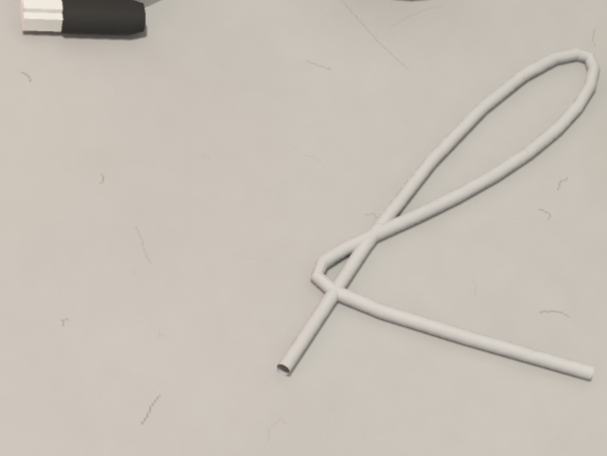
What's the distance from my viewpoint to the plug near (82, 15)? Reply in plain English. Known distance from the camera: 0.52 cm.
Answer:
That 0.52 cm doesn't fit this picture. I'd estimate 66.6 cm.
